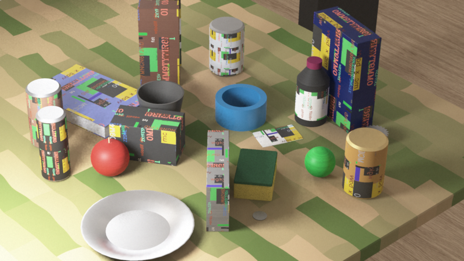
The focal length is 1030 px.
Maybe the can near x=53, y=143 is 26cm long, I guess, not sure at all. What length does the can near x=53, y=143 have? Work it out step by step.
Distance ≈ 184.0 cm
Edges: (49, 106), (57, 181)
Span in the image = √((57 − 49)² + (181 − 106)²) = 75 px
Real span = distance × span in the image / focal length = 184.0 × 75 / 1030 = 13.4 cm
